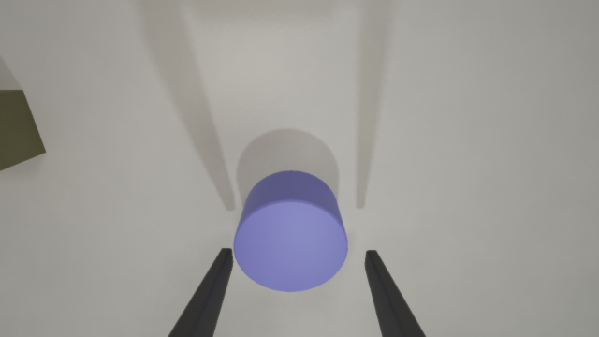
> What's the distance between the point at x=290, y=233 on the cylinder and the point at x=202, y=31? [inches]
approx 3.9in
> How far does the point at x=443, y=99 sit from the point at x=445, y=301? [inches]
Around 5.5in.
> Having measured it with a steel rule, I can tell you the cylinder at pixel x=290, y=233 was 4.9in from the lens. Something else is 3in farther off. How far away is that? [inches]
That would be 7.9in.
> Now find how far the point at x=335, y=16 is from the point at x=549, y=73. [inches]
I get 4.2in.
